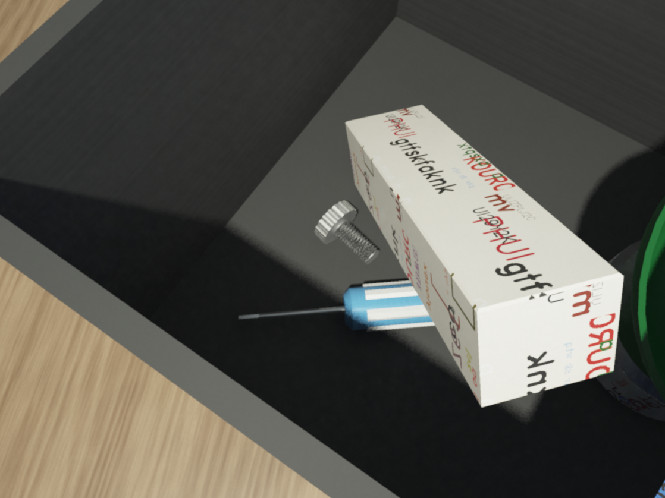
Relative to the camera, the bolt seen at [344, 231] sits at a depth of 299mm.
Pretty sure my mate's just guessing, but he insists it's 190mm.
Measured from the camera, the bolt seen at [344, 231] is 299mm away.
